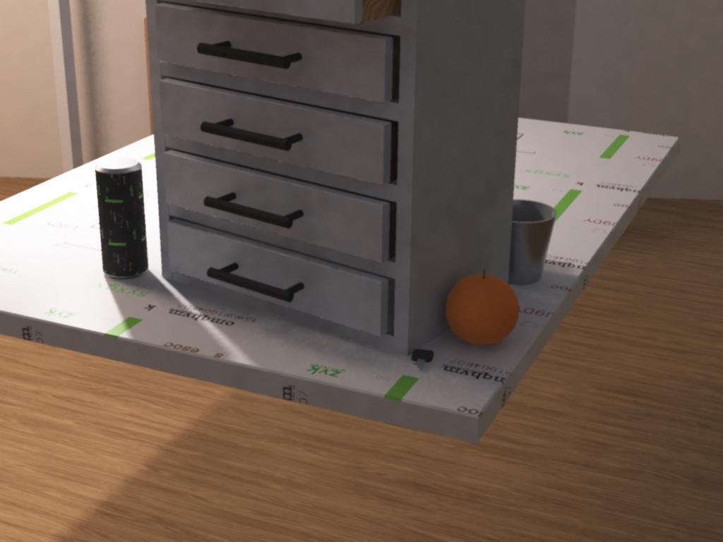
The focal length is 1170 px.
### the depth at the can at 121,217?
approx. 132.5 cm

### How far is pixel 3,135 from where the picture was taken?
approx. 373.2 cm

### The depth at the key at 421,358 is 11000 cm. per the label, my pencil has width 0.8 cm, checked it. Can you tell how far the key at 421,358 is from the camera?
11000 cm can't be right. It looks like about 116.9 cm.

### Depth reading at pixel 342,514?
approx. 204.7 cm

